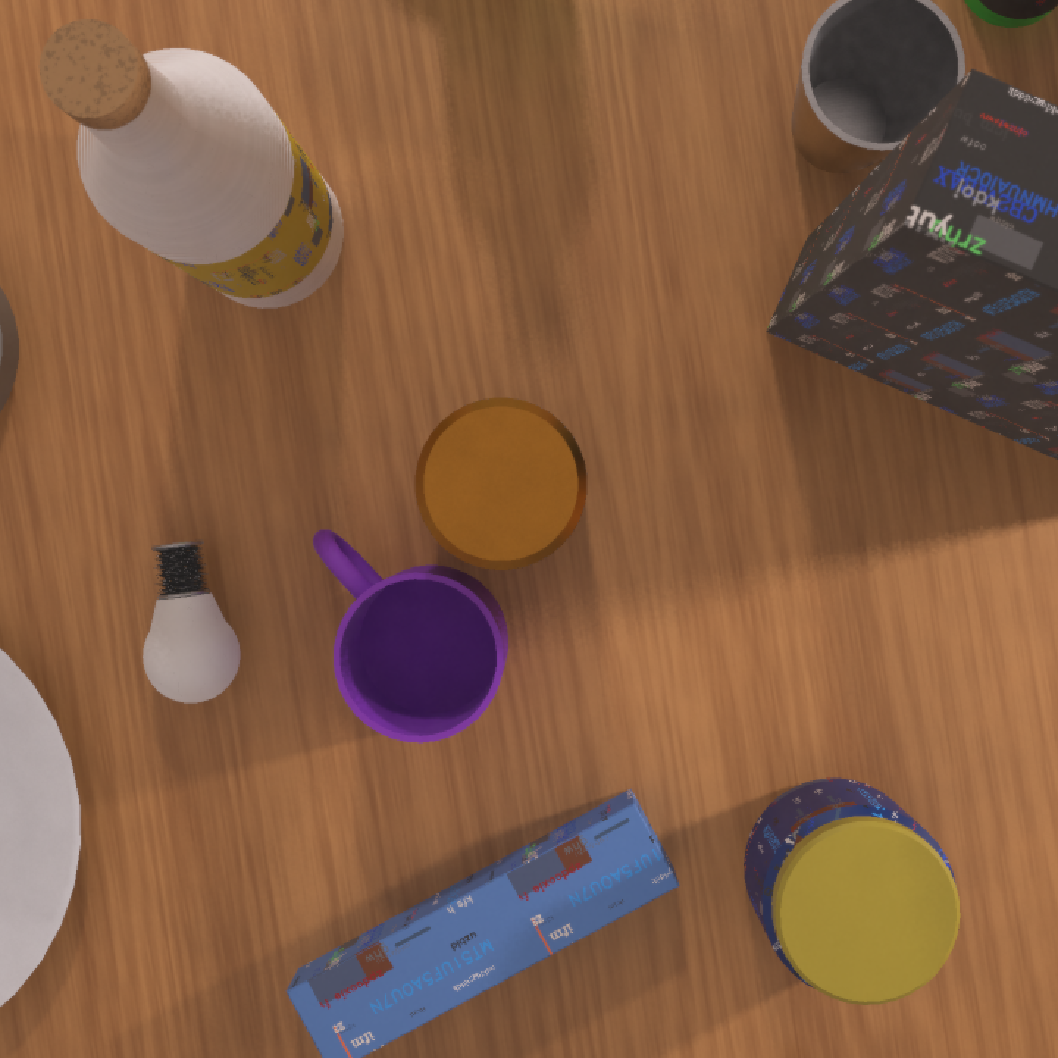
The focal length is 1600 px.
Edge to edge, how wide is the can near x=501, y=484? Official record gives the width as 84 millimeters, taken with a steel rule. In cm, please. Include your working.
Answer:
Real size ≈ 8.4 cm (given)
There's nothing to calculate: the width is 8.4 cm.
